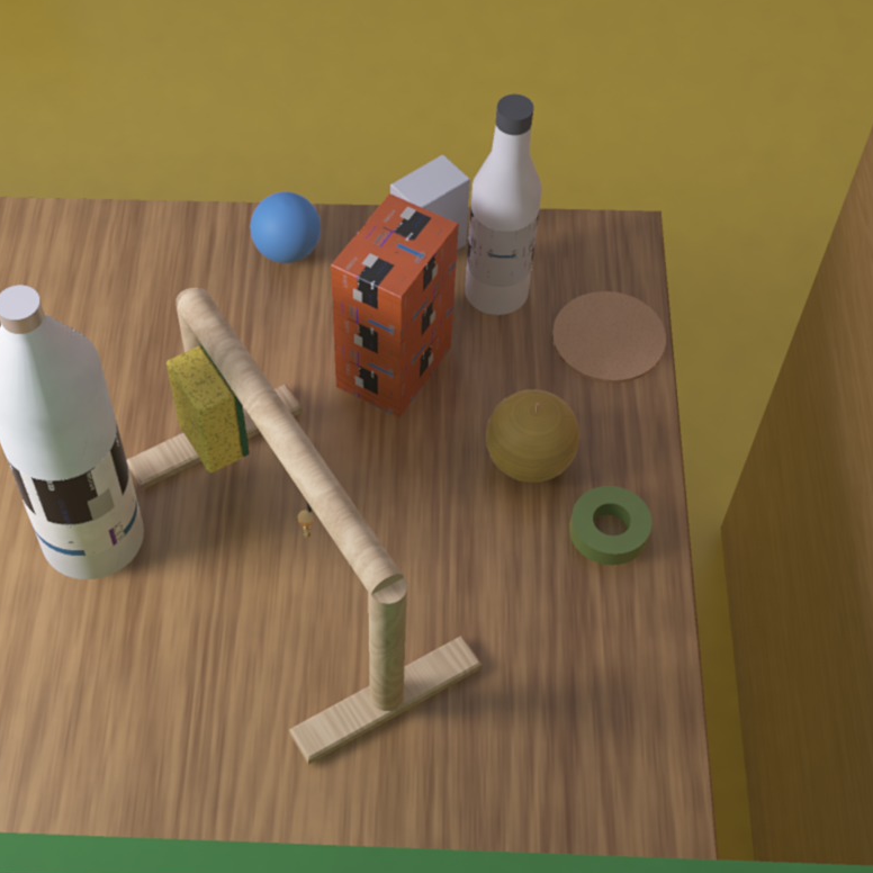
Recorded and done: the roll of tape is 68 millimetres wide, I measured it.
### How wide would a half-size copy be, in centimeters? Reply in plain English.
That comes to 3.4 cm.

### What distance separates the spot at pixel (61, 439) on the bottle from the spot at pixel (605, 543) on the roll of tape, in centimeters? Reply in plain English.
46.1 cm

